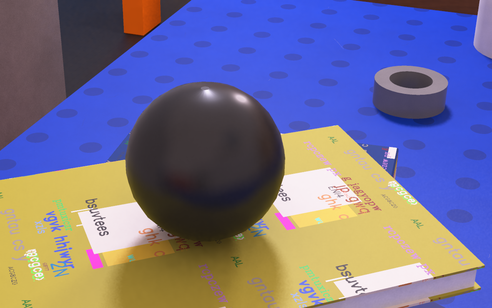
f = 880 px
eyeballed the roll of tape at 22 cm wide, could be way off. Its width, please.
Approx. 5.2 cm.
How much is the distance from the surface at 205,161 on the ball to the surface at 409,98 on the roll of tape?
Approx. 37.1 cm.
